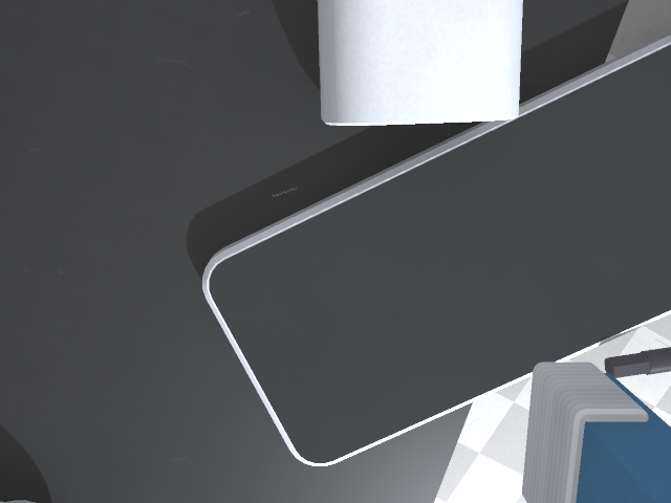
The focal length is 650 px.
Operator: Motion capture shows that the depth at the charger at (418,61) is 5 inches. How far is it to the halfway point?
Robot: It works out to 2.5 inches.
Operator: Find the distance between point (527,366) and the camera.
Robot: That's 7.2 inches.
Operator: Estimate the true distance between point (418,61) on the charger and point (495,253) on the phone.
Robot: 2.6 inches
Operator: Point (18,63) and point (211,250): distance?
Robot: I get 2.7 inches.
